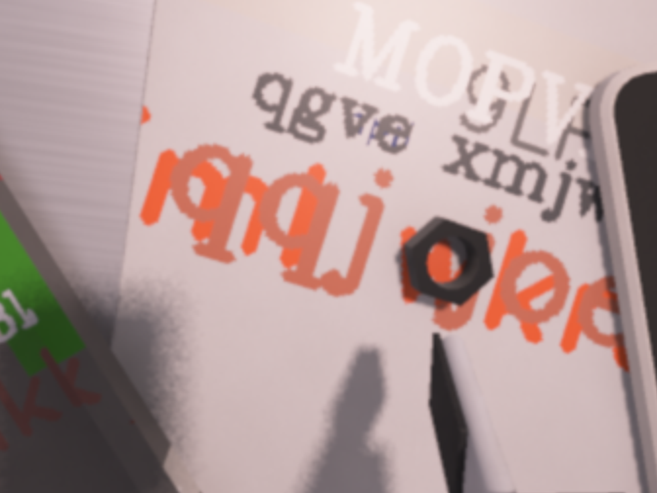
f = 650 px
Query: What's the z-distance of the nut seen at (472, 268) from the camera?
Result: 13.7 centimetres.
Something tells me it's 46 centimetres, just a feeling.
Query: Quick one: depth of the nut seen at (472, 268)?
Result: 13.7 centimetres.
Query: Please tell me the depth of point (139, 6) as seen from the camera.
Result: 12.8 centimetres.
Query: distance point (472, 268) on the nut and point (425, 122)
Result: 3.3 centimetres.
